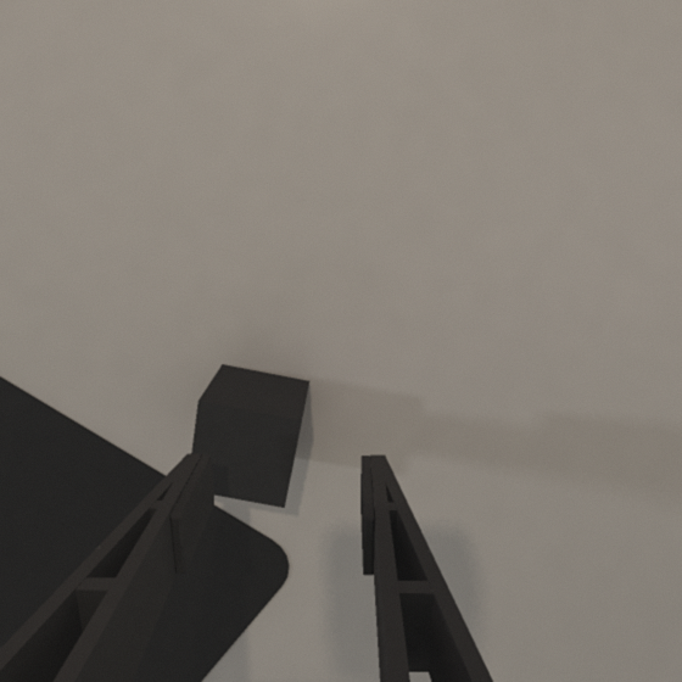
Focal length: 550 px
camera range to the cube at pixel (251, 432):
15.8 centimetres.
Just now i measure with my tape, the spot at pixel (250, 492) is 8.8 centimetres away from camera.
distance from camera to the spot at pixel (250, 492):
8.8 centimetres.
